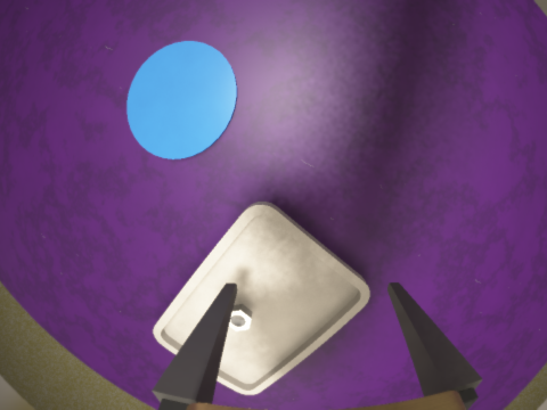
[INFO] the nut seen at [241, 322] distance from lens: 20.7 centimeters
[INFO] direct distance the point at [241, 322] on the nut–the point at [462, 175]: 22.1 centimeters
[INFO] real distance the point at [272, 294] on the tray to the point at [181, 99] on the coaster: 16.4 centimeters
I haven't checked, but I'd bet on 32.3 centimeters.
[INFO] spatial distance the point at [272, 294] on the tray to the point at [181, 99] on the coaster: 16.4 centimeters
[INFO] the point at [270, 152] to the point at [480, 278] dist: 22.9 centimeters
